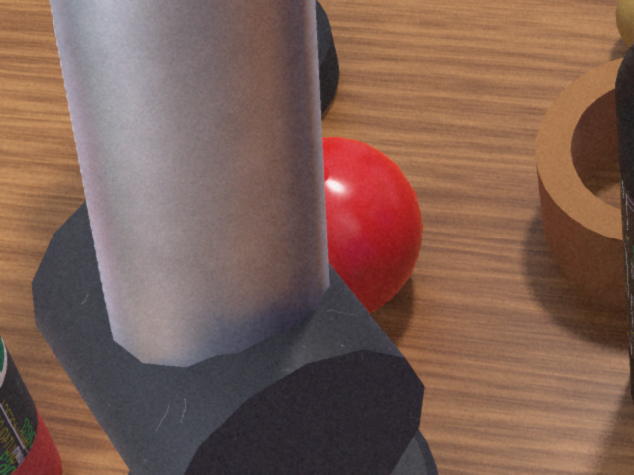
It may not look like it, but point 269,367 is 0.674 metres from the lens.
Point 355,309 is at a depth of 0.713 metres.
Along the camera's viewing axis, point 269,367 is 0.674 metres out.
